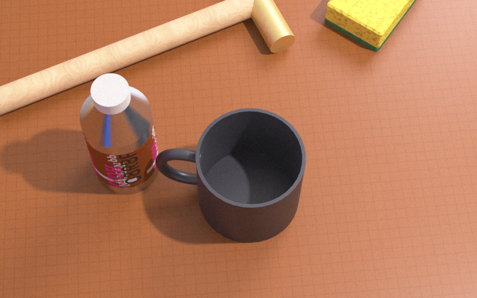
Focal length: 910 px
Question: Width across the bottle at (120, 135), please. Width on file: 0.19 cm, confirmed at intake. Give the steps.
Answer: 0.19 cm can't be right, so I'll go by the picture.
Depth ≈ 75.0 cm
Edges: (85, 139), (153, 128)
Span in the image = sqrt((153 - 85)^2 + (139 - 128)^2) = 69 px
Physical span = depth * span in the image / focal length = 75.0 * 69 / 910 = 5.7 cm
